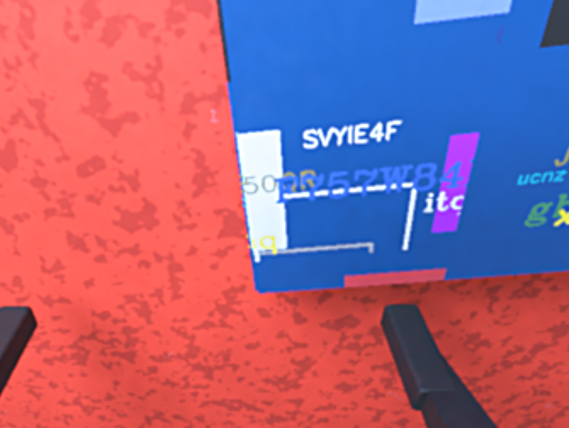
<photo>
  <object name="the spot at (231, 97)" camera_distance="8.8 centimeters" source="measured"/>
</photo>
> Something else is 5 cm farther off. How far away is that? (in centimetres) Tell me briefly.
It works out to 13.8 cm.
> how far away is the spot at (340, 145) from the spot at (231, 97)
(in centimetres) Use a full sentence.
The direct distance between the spot at (231, 97) and the spot at (340, 145) works out to 2.8 cm.
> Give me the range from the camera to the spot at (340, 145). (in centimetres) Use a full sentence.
Relative to the camera, the spot at (340, 145) sits at a depth of 9.7 cm.
